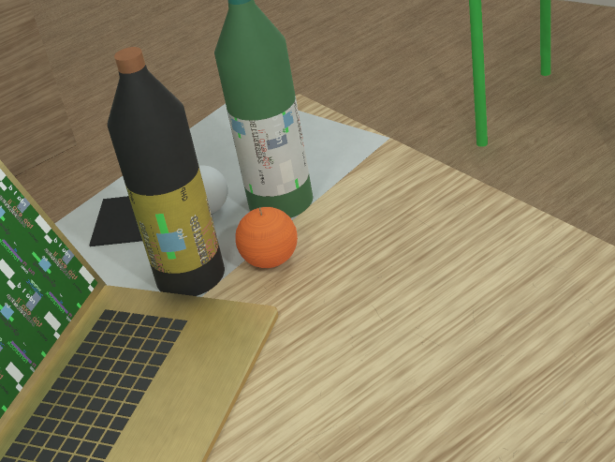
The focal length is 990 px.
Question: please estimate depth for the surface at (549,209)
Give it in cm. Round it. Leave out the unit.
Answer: 228

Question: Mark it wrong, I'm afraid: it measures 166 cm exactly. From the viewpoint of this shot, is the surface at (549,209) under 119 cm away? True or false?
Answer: False.

